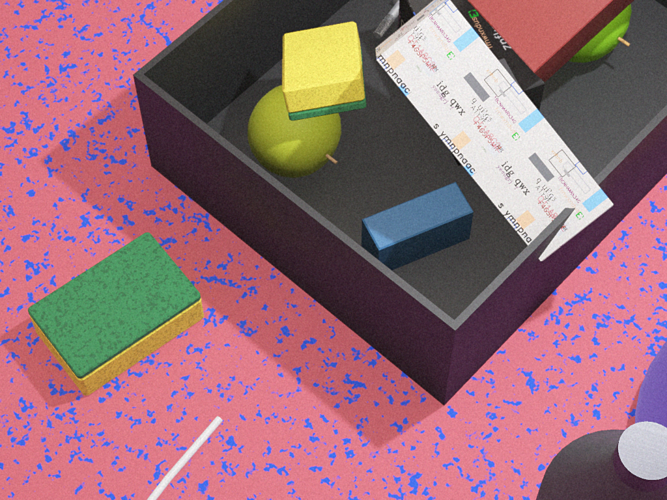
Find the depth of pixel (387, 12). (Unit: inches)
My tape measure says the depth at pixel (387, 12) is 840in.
I think there's been a mix-up: it looks like 49in, not 840in.

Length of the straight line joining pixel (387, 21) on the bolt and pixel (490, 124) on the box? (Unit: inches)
9.9in

